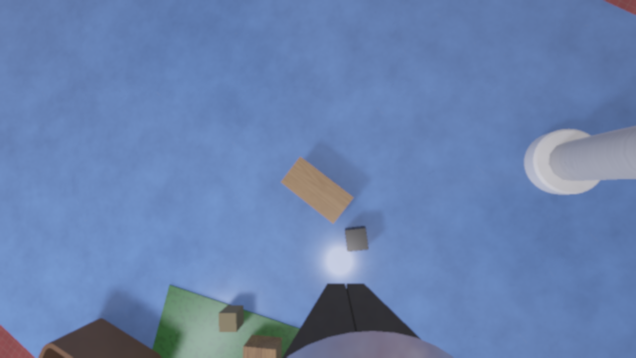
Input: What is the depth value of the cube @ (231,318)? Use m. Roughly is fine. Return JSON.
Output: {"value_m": 0.4}
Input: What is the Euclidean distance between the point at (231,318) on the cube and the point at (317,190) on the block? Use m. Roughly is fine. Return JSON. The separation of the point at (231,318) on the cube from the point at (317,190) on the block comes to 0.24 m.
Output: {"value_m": 0.24}
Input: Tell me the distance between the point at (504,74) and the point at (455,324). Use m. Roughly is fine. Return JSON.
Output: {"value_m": 0.39}
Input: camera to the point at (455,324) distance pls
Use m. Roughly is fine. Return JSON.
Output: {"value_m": 0.4}
